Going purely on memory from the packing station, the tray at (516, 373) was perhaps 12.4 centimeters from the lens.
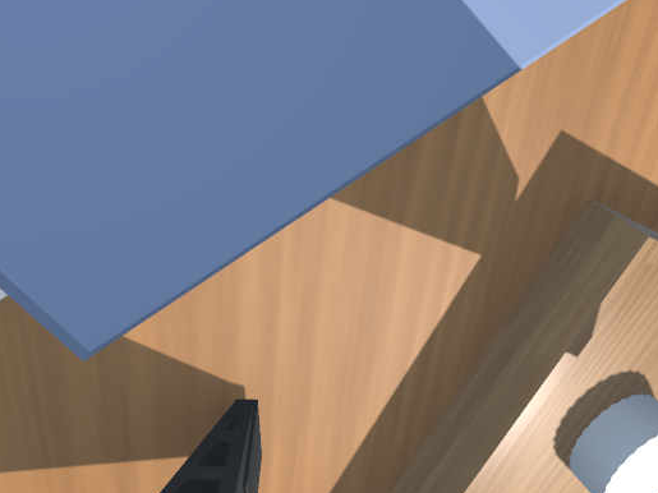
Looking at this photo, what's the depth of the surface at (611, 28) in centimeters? about 11.4 centimeters
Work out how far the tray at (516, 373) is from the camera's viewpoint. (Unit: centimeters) about 13.6 centimeters
